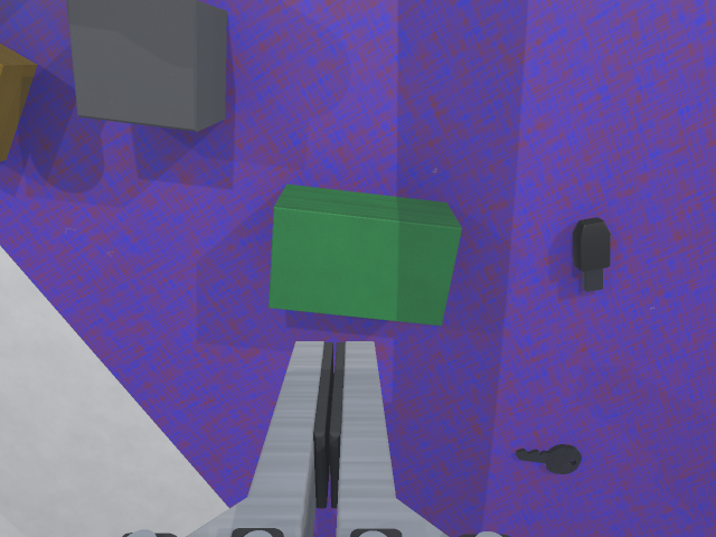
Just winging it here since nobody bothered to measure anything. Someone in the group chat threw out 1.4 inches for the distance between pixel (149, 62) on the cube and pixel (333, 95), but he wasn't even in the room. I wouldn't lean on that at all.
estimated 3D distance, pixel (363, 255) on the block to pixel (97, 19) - 4.8 inches.
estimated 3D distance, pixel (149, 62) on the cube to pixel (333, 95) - 3 inches.
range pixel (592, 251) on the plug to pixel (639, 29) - 3.7 inches.
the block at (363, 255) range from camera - 7.9 inches.
